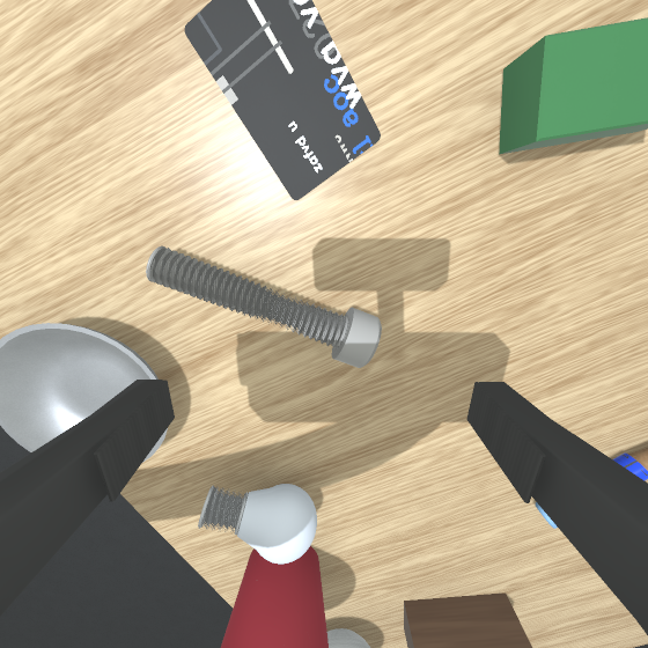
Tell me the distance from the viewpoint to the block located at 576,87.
4.6 inches

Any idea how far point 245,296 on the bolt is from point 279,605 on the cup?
8.2 inches

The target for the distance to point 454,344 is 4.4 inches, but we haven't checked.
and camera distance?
7.4 inches

